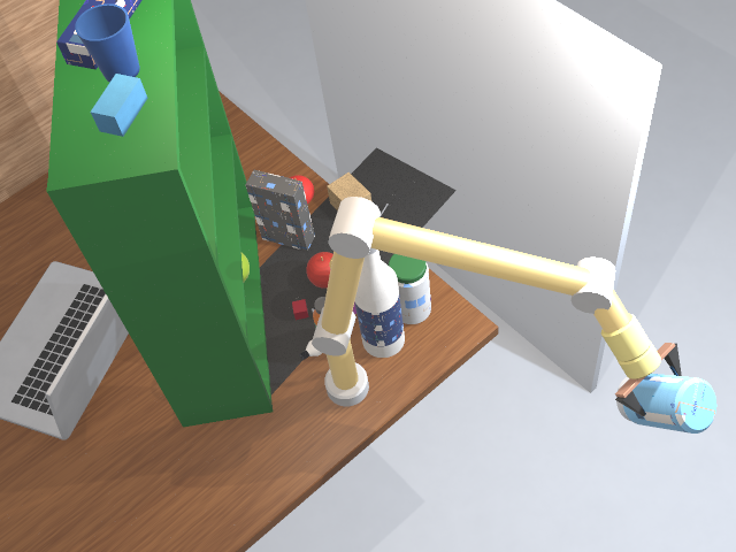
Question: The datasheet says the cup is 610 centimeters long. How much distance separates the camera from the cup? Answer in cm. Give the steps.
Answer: 610 centimeters can't be right, so I'll go by the picture.
Actual span ≈ 8.6 cm
Edges: (98, 6), (113, 75)
Apparent span = √((113 - 98)² + (75 - 6)²) = 71 px
Focal length ≈ 980 px
Distance = focal length × actual span / apparent span = 980 × 8.6 / 71 = 118.7 cm
